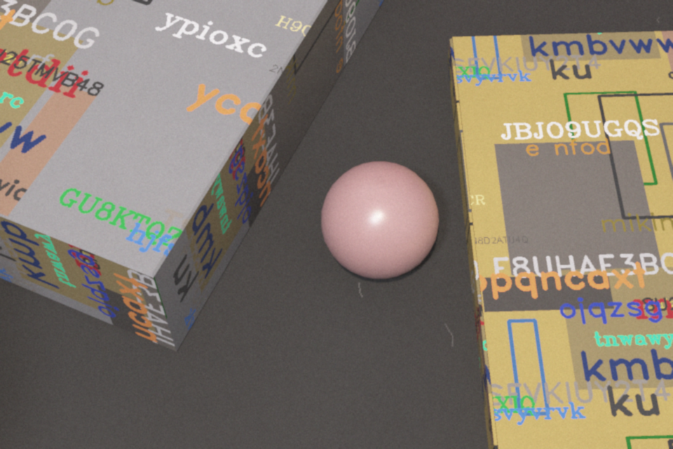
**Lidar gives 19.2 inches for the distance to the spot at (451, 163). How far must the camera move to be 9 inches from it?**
It works out to 10.2 inches.

